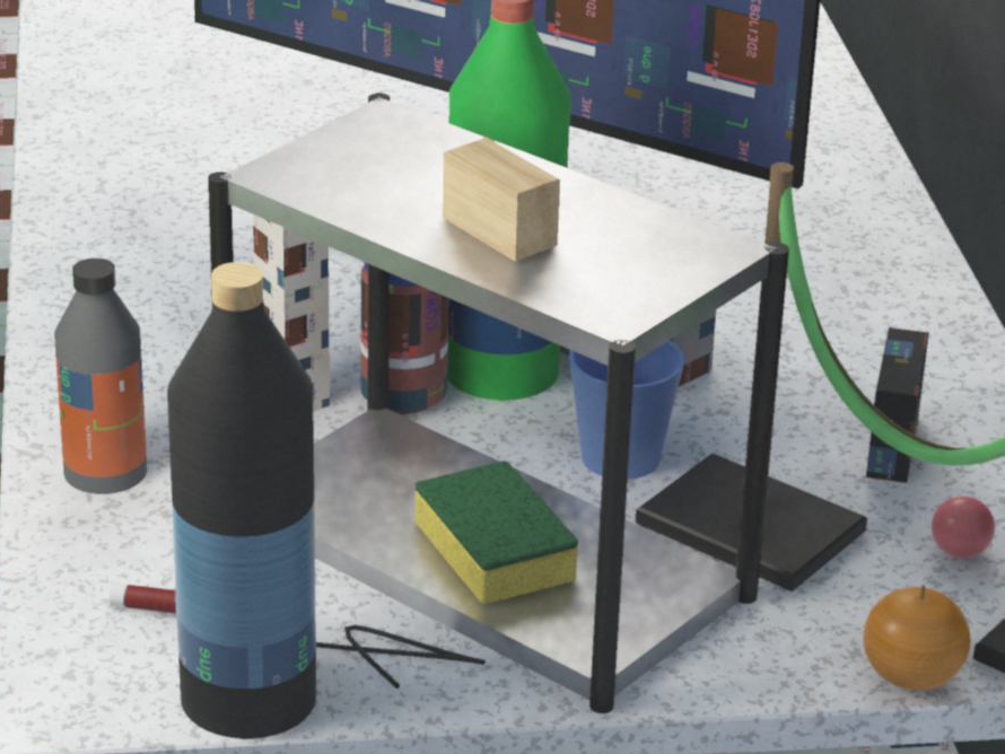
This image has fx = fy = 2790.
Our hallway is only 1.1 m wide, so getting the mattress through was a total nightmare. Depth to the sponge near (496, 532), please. 1.86 m
